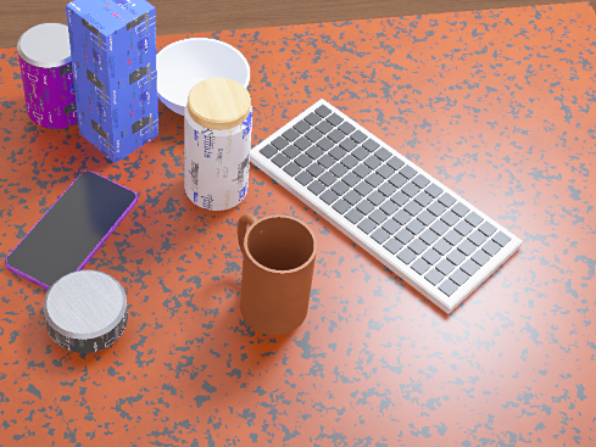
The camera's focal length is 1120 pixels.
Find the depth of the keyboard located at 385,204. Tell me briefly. Somewhere near 1265 millimeters.
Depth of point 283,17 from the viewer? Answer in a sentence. It's roughly 2704 millimeters from the lens.
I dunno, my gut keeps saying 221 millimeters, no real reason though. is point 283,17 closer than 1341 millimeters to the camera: nope
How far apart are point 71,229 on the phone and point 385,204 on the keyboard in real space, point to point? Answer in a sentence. My estimate is 352 millimeters.
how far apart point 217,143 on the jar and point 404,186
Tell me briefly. About 240 millimeters, straight-line.
